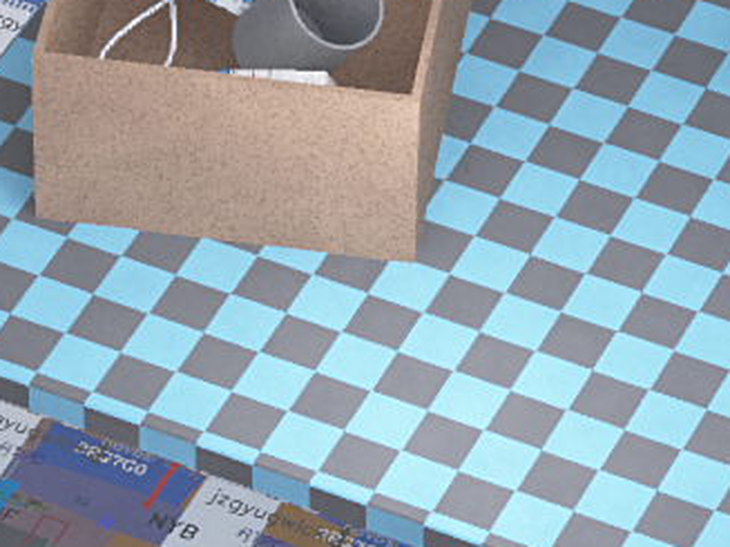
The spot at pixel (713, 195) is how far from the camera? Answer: It's 5.15 meters away.
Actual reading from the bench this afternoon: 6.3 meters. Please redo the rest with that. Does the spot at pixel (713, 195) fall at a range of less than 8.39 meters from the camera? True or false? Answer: True.
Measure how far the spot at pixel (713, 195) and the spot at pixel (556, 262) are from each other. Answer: I get 0.18 meters.
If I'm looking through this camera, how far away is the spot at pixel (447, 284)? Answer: The camera is 6.21 meters from the spot at pixel (447, 284).
